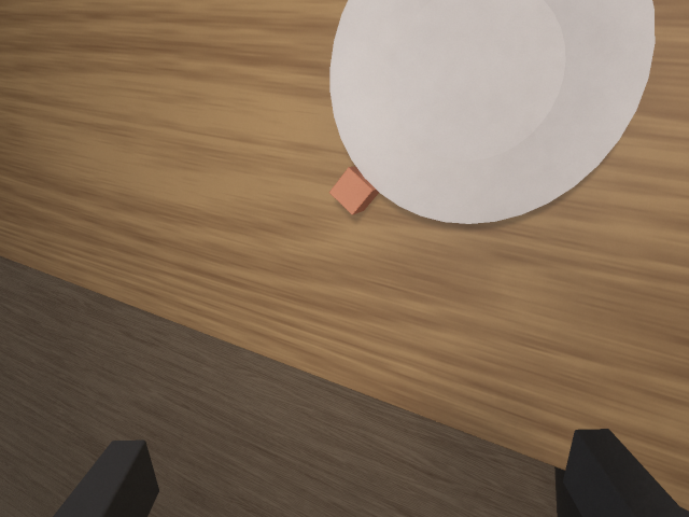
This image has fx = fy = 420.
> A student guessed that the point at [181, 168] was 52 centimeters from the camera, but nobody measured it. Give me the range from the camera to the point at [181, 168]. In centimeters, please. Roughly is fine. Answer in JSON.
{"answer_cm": 41}
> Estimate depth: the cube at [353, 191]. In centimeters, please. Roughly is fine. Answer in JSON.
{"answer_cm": 32}
